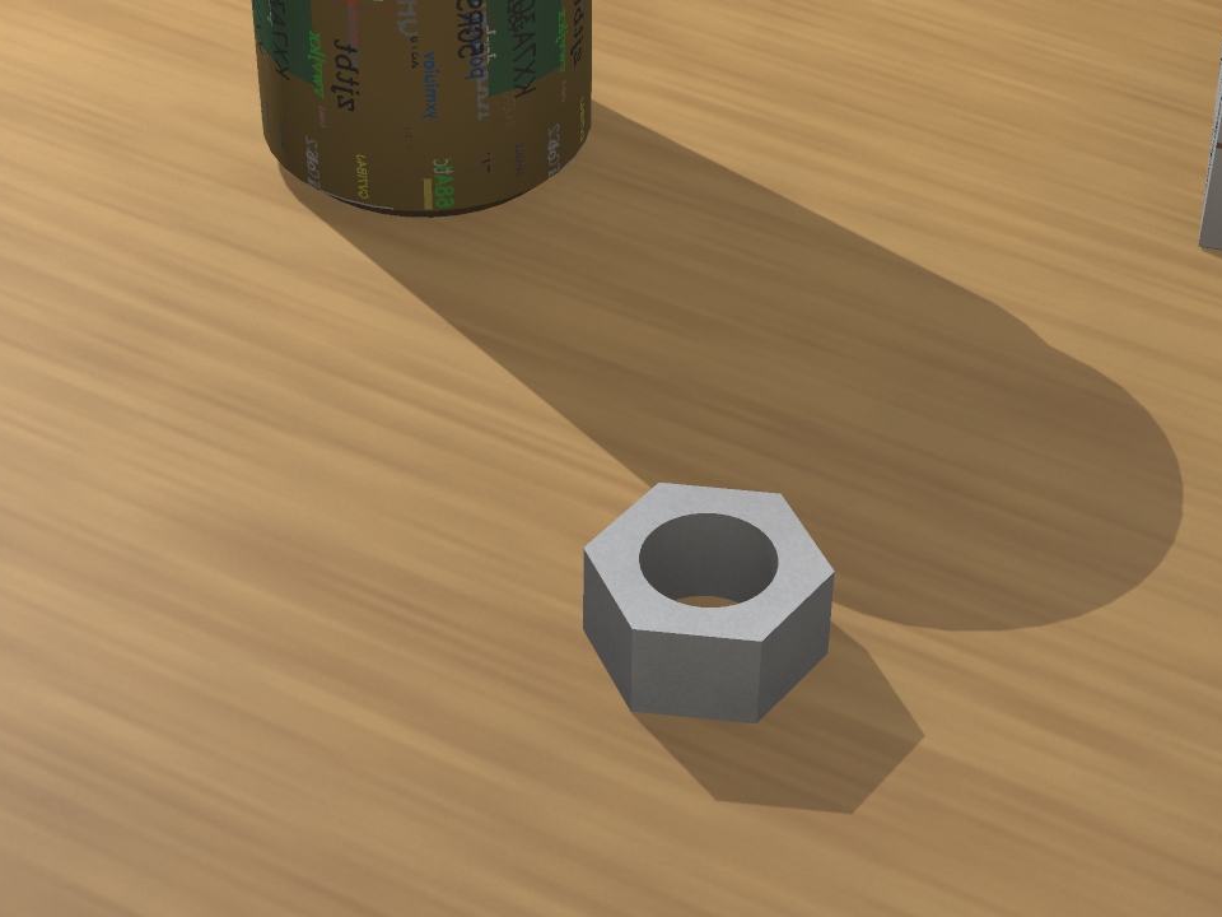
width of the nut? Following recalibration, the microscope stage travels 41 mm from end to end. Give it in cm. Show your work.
Depth ≈ 49.4 cm
Opposite edges: (583, 591), (830, 614)
Size in the image = √((830 - 583)² + (614 - 591)²) = 248 px
Focal length ≈ 2800 px
Real size = depth · size in the image / focal length = 49.4 · 248 / 2800 = 4.4 cm
